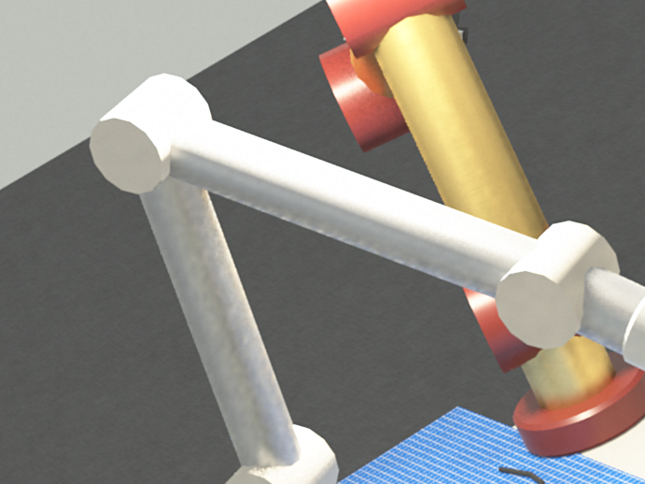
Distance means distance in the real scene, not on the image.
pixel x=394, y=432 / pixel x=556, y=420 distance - 1.95 meters.
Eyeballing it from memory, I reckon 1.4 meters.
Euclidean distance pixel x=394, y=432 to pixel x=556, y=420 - 1.95 meters.
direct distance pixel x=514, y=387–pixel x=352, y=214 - 2.36 meters.
